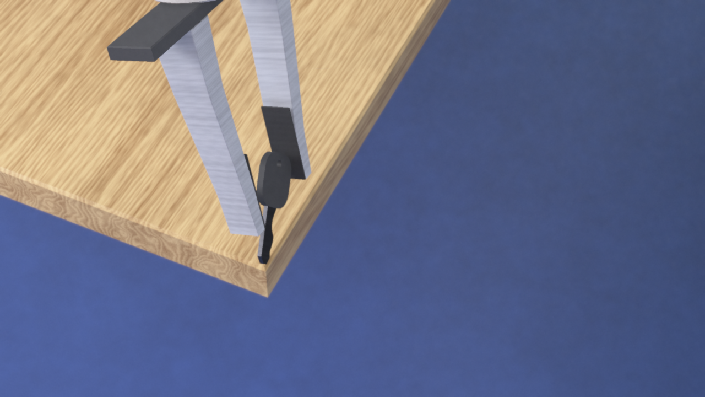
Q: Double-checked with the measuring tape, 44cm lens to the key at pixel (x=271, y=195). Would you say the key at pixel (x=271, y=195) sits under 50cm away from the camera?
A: Yes
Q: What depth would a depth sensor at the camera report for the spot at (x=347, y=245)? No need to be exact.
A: 120cm
